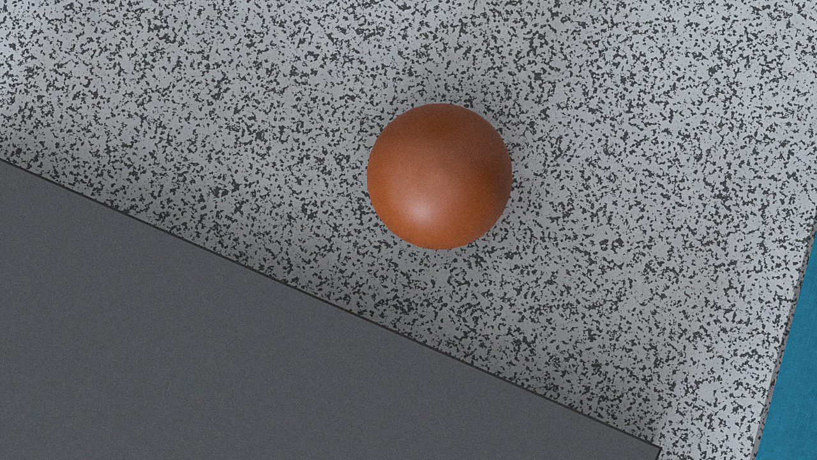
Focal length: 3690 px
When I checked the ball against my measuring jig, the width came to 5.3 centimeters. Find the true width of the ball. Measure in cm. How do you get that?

Actual span = 5.3 cm (as stated)
So the width is 5.3 cm.
